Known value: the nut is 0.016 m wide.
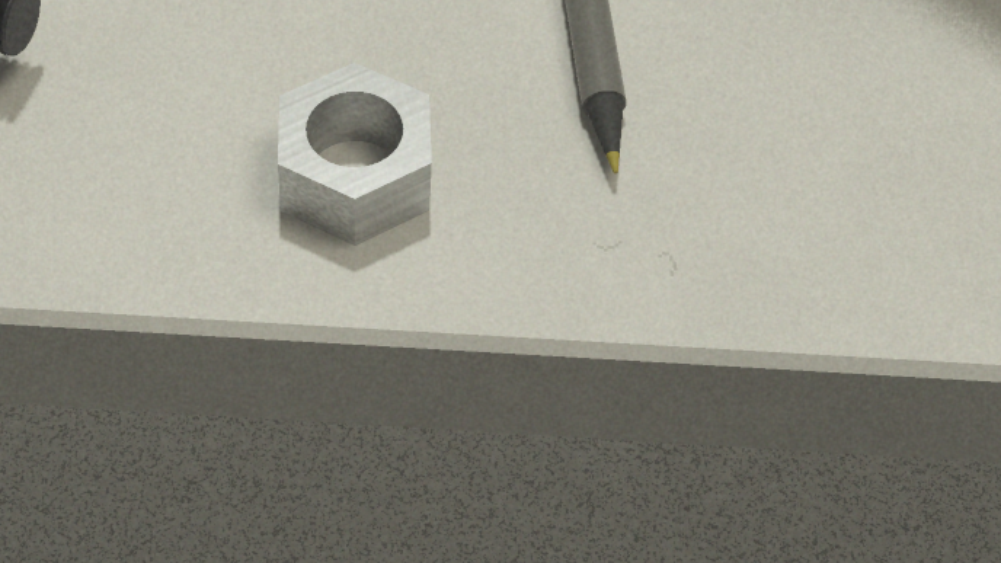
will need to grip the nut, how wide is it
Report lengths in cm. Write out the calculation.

Physical span = 1.6 cm (as stated)
There's nothing to calculate: the width is 1.6 cm.
